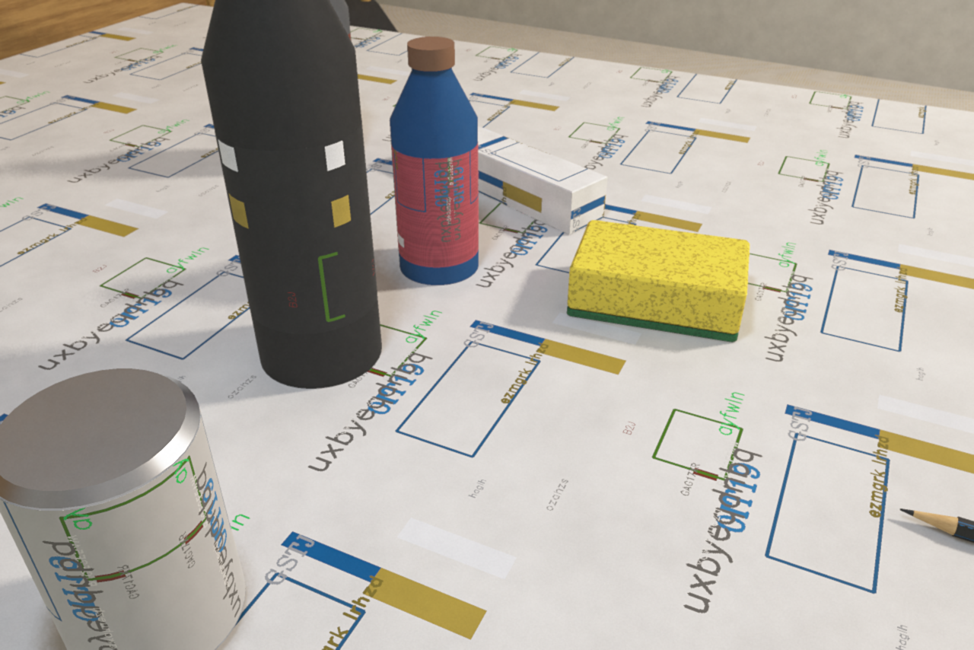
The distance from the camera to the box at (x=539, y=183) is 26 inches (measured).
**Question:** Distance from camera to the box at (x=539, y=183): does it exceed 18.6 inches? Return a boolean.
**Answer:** True

